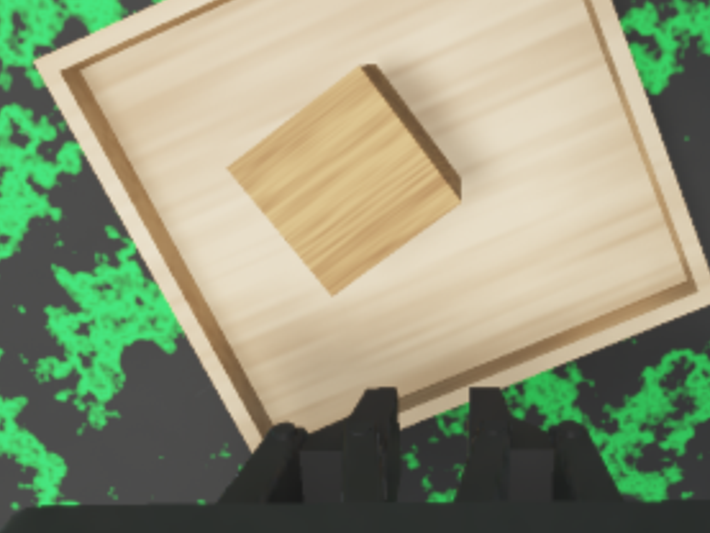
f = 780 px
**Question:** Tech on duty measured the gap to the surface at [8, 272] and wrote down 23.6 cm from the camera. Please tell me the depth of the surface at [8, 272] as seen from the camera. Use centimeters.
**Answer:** 23.6 cm

